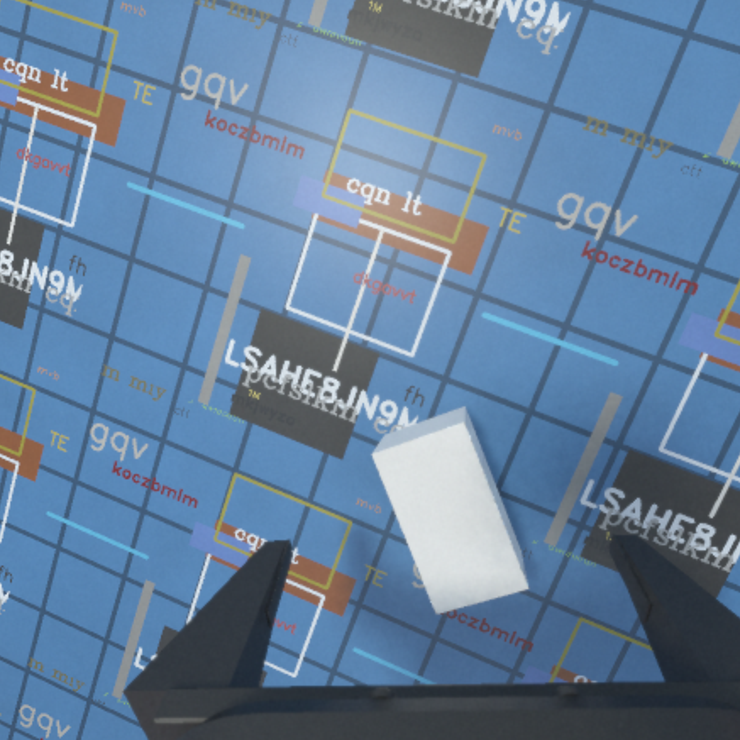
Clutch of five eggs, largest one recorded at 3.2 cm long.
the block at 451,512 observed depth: 14.9 cm
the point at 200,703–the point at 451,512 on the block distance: 8.5 cm
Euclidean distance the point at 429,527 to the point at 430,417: 4.1 cm
